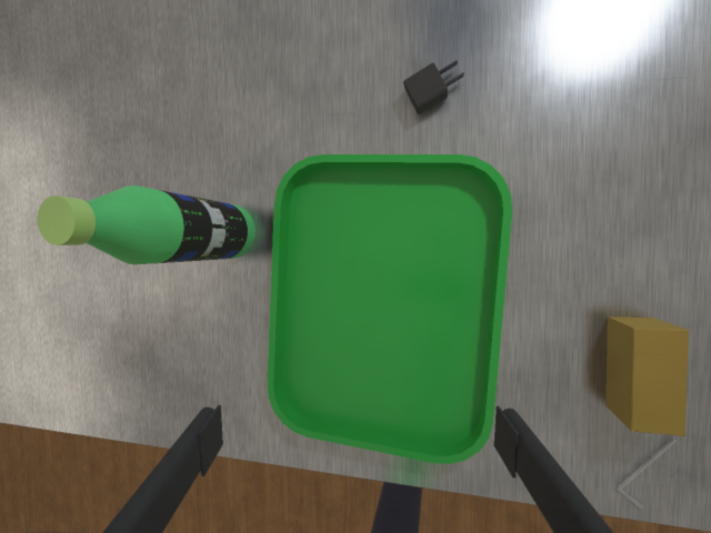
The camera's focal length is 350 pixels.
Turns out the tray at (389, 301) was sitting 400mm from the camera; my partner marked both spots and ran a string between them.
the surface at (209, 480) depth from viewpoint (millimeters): 1346
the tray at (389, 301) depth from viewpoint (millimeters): 400
